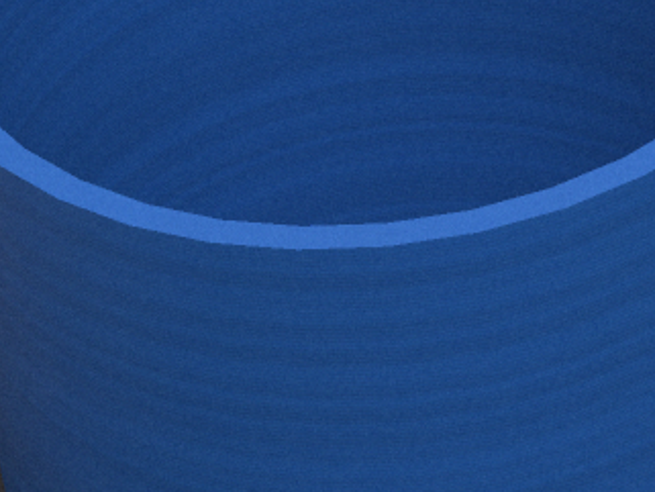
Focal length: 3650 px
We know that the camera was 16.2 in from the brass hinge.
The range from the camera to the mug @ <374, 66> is 16 in.
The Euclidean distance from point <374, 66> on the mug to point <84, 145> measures 1.4 in.
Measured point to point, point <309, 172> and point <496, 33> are 1.1 in apart.
